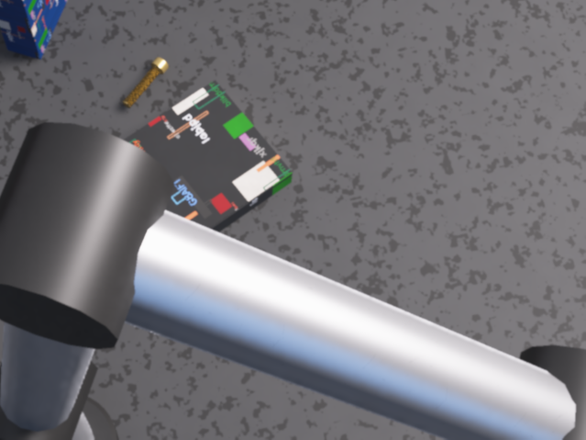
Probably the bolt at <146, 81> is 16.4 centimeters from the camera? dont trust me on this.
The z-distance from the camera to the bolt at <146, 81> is 119 centimeters.
